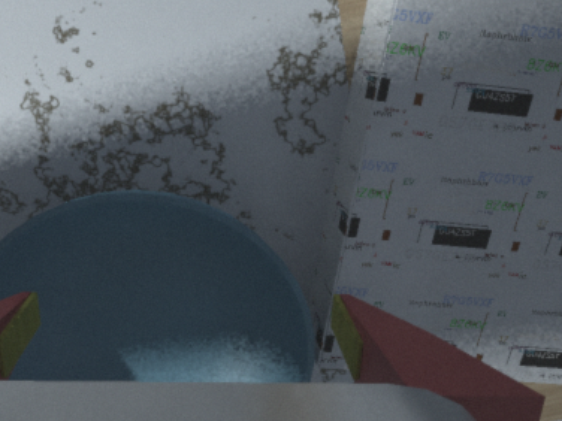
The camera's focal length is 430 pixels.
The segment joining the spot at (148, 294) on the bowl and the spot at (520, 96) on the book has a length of 0.19 metres.
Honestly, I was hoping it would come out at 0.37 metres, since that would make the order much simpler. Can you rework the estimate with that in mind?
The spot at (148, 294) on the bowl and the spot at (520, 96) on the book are 0.19 metres apart.
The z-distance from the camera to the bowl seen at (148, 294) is 0.21 metres.
